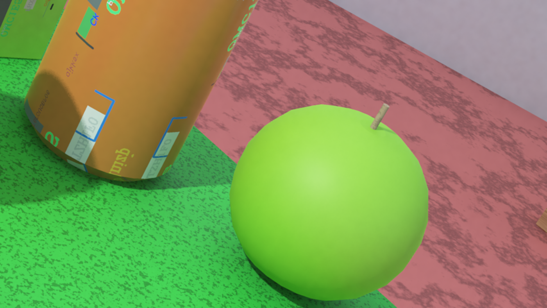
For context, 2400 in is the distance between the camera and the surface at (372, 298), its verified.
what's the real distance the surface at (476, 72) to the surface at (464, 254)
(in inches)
about 44.2 in
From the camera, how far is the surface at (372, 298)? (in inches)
2400 in can't be right. It looks like about 19.5 in.
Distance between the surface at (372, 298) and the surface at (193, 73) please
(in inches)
about 4.7 in
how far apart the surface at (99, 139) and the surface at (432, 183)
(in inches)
about 90.7 in
